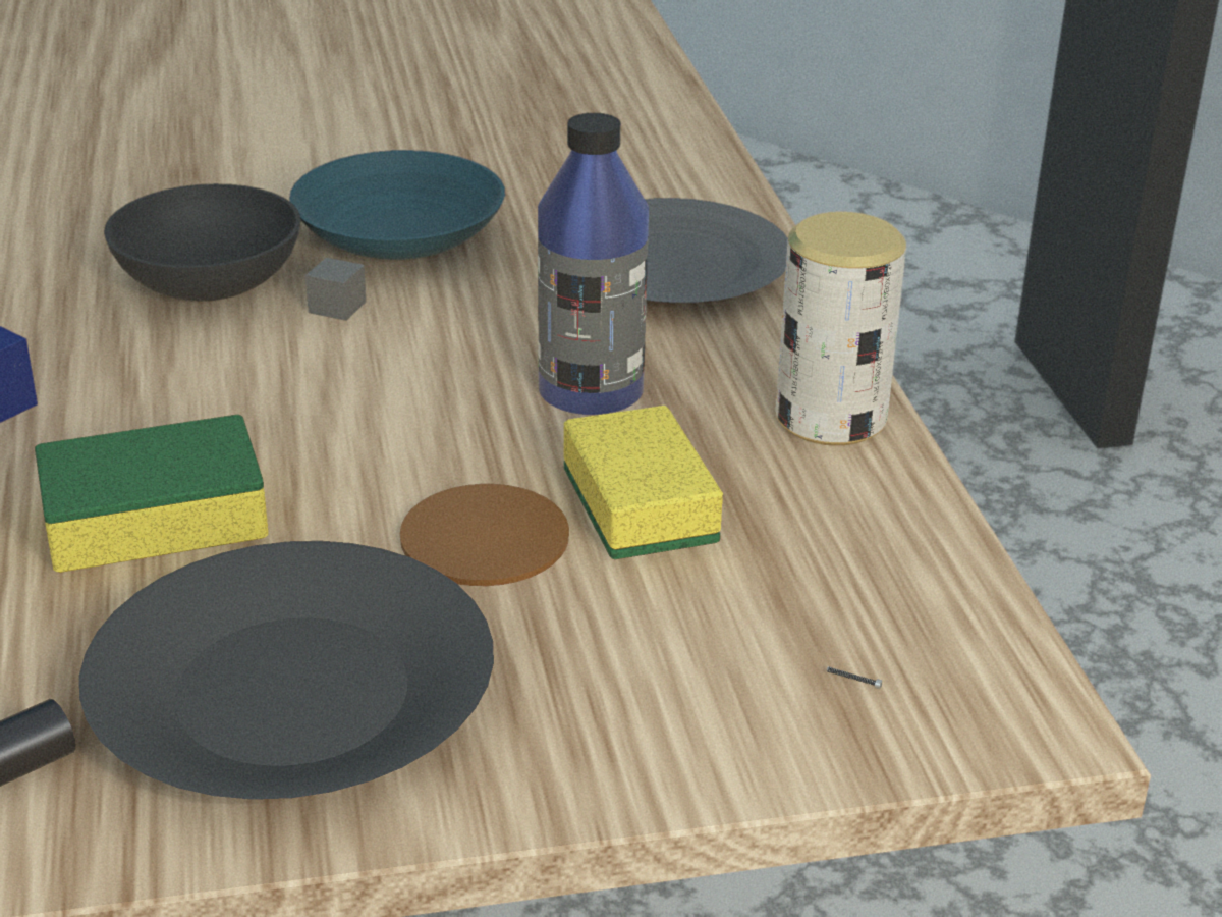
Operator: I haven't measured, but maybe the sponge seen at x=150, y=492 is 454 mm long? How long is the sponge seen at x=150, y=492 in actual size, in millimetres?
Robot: 112 millimeters
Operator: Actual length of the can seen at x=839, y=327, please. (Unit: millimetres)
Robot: 134 millimeters
